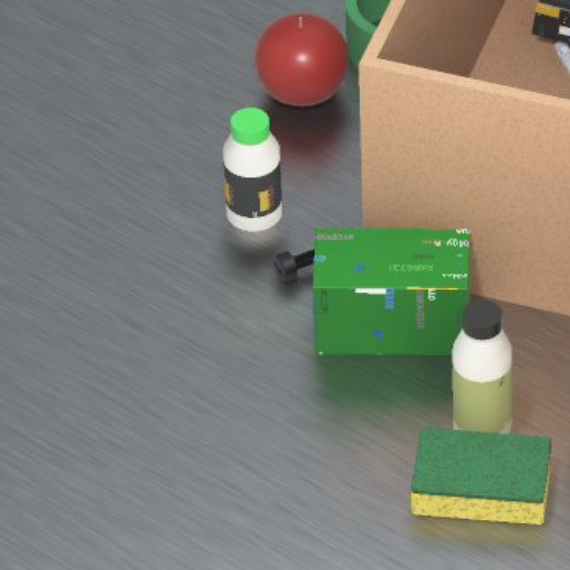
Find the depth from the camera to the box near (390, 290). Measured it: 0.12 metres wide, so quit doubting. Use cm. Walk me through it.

Physical size ≈ 12.0 cm (your figure)
Opposite edges: (313, 292), (469, 292)
Size in pixels = 469 - 313 = 156 px
Focal length ≈ 4500 px
Depth = focal length · physical size / size in pixels = 4500 · 12.0 / 156 = 346.2 cm
